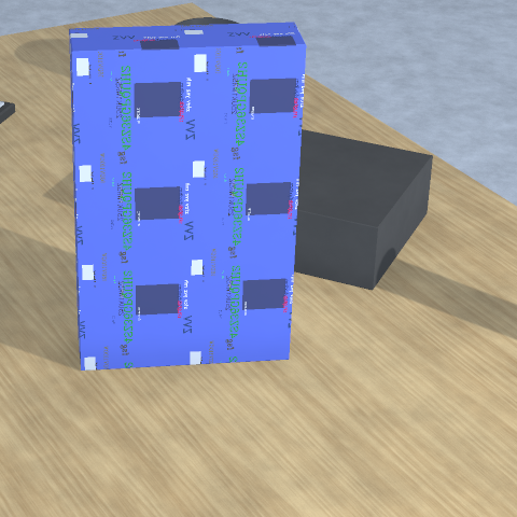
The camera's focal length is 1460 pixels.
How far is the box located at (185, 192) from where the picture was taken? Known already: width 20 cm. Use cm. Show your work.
Real span ≈ 20.0 cm, as given
Edge pixels: (75, 199), (298, 192)
Span in pixels = √((298 - 75)² + (199 - 192)²) = 223 px
Depth = focal length × real span / span in pixels = 1460 × 20.0 / 223 = 130.9 cm
